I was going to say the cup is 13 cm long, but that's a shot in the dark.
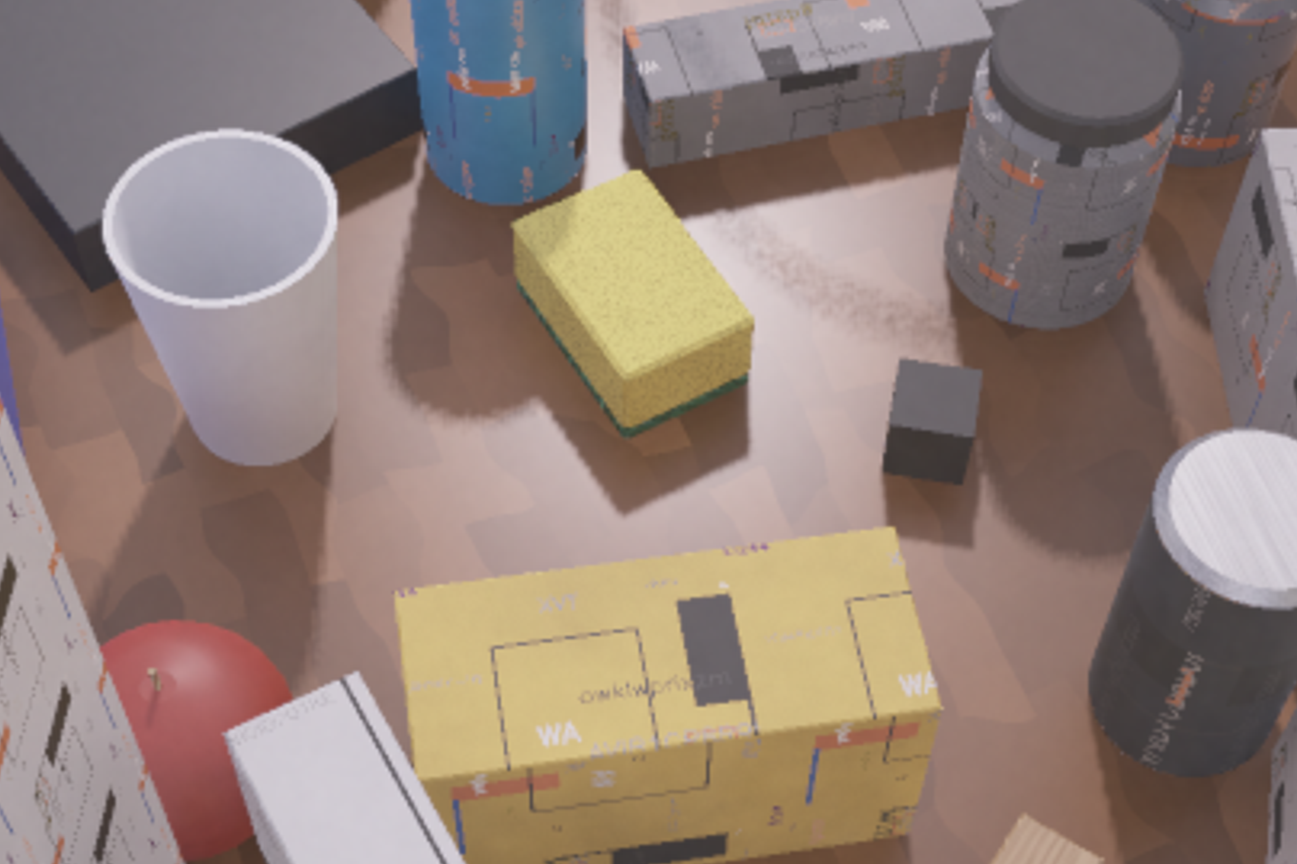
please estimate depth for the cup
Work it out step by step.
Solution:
Actual size ~ 11.8 cm
Edges: (219, 133), (219, 454)
Apparent size = 454 - 133 = 321 px
Focal length ~ 2210 px
Distance = focal length * actual size / apparent size = 2210 * 11.8 / 321 = 81.2 cm
